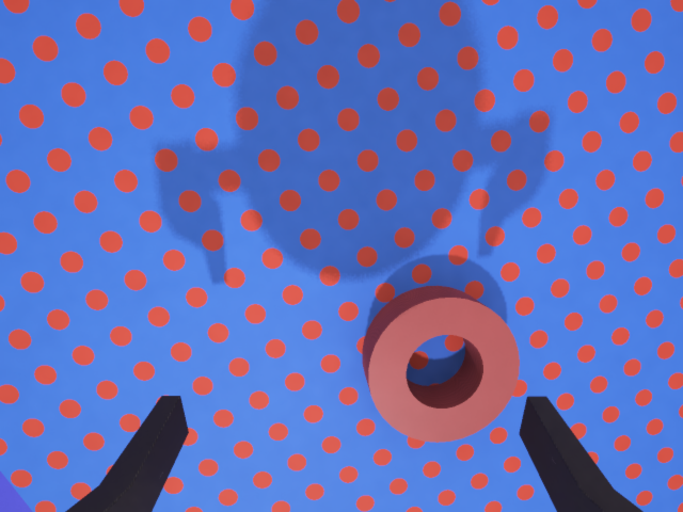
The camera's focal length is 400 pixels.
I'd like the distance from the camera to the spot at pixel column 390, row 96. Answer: 158mm
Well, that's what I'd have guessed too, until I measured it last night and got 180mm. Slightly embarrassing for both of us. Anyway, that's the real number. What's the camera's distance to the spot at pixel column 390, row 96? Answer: 180mm
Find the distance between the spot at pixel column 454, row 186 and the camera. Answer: 189mm
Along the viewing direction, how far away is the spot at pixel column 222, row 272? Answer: 188mm
